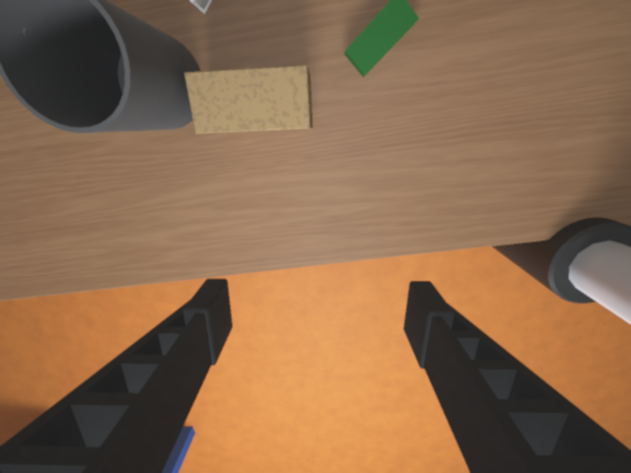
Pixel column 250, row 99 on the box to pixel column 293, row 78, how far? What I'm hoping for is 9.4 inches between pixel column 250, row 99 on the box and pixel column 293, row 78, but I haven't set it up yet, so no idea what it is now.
1.4 inches

